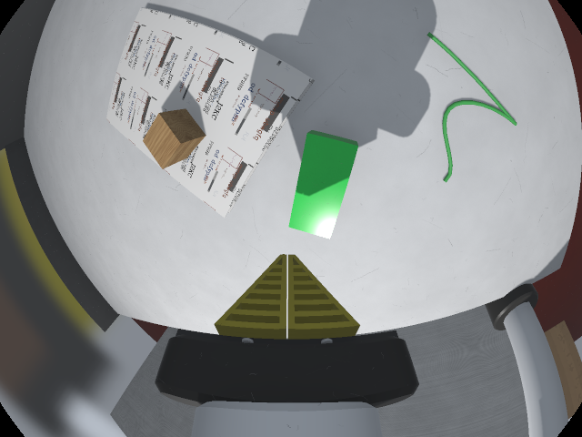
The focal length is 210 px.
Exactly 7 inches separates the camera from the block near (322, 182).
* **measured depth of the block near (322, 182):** 7 inches
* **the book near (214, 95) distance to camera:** 7 inches
